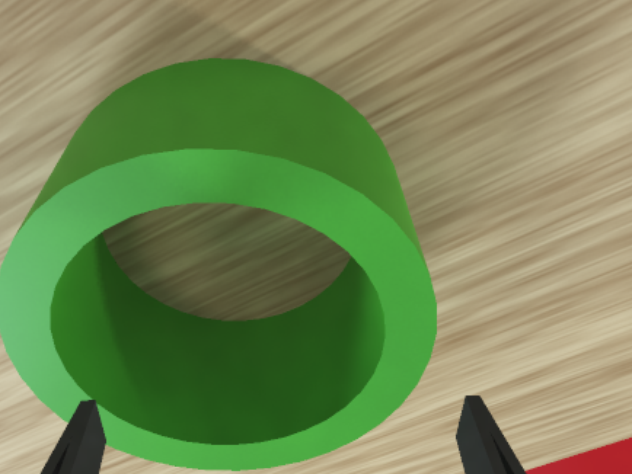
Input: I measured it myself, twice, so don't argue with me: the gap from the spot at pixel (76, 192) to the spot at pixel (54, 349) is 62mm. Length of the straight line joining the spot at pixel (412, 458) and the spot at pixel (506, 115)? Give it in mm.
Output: 206 mm
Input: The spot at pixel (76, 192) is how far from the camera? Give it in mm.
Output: 163 mm
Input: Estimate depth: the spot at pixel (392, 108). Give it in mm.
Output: 227 mm
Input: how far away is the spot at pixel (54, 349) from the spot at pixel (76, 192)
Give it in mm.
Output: 62 mm
